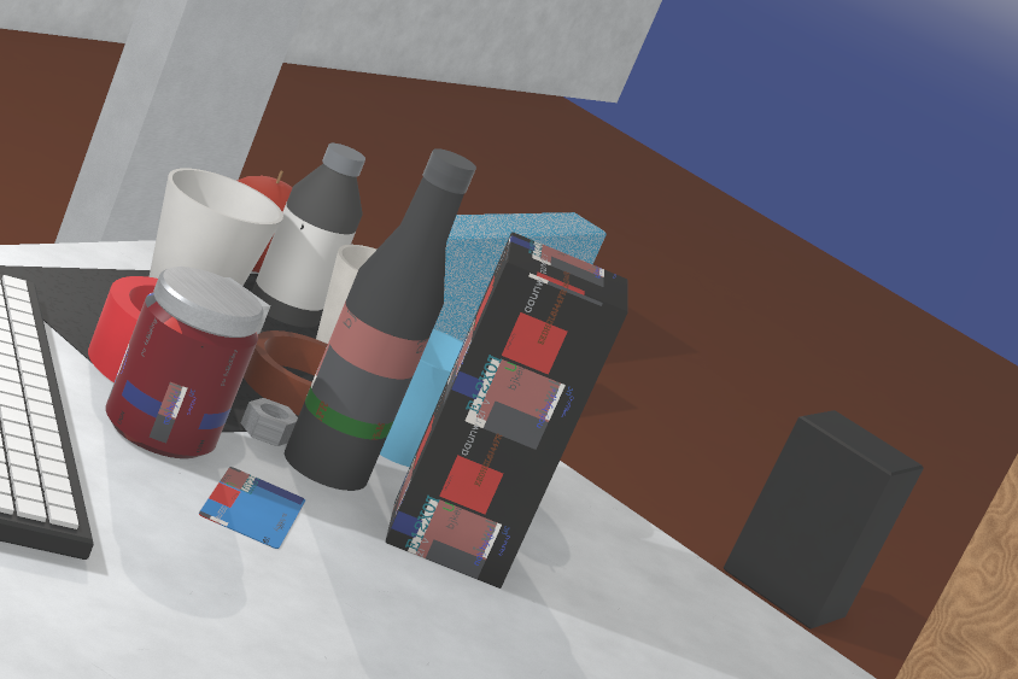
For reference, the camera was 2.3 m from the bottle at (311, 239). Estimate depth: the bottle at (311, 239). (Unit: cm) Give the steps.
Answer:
Depth = 230.0 cm (your figure)
There's nothing to calculate: the depth is 230.0 cm.
